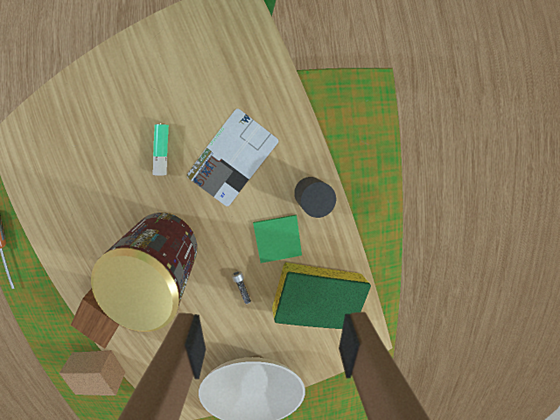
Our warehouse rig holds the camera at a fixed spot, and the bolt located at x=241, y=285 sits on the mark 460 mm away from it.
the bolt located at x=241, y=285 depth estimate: 460 mm
